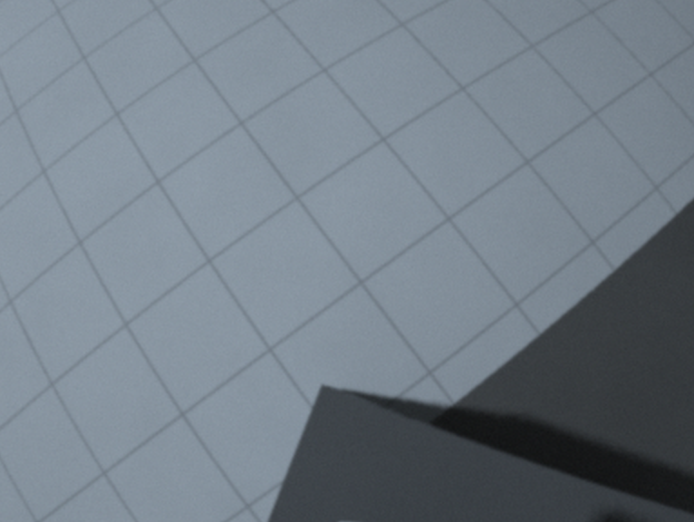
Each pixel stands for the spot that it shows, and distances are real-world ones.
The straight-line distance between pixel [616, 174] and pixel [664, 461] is 127 mm.
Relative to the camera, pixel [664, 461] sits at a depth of 197 mm.
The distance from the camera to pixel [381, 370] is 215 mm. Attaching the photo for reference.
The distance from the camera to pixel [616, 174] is 231 mm.
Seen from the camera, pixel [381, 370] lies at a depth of 215 mm.
